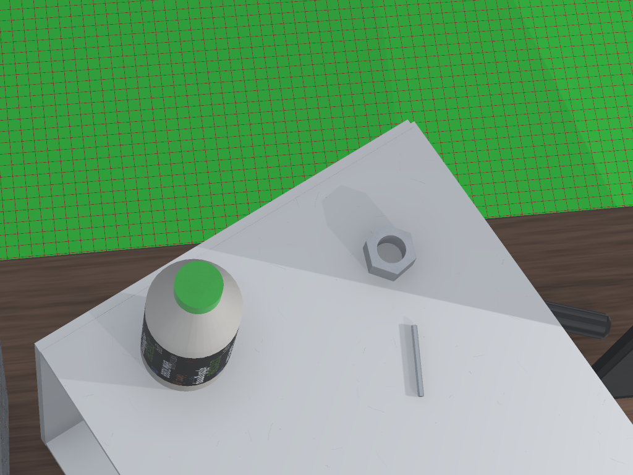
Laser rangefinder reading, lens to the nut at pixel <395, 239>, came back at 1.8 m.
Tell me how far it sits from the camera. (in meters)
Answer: 1.8 m
